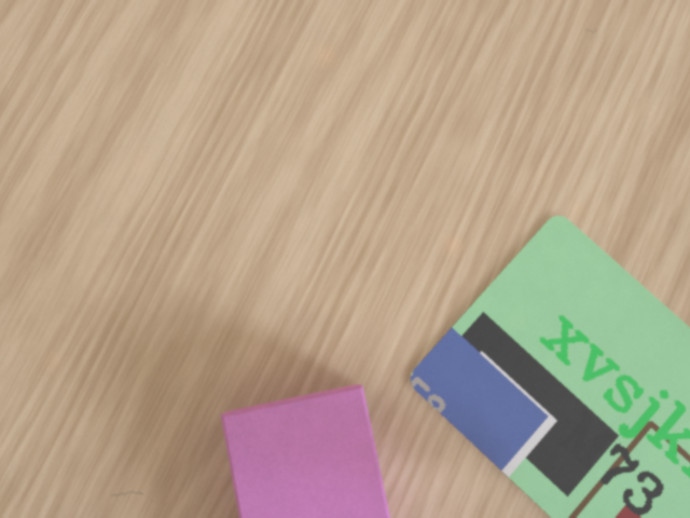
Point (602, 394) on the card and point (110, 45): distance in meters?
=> My estimate is 0.141 m.
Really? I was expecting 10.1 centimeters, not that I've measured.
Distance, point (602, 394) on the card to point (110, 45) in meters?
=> roughly 0.141 m
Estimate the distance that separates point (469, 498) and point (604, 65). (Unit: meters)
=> I get 0.108 m.
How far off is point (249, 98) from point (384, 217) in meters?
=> Close to 0.043 m.
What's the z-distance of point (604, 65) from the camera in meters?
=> It's roughly 0.184 m from the lens.
